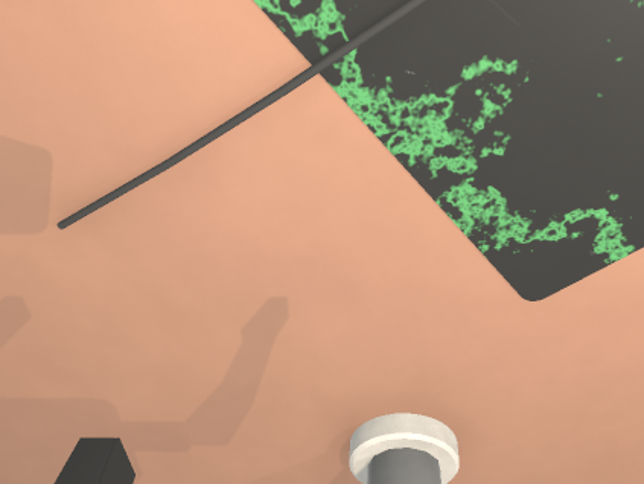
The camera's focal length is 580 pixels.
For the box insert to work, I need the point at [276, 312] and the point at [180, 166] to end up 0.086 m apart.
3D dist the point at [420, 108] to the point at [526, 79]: 0.052 m
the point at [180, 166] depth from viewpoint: 0.33 m
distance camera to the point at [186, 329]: 0.409 m
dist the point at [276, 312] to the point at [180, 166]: 0.119 m
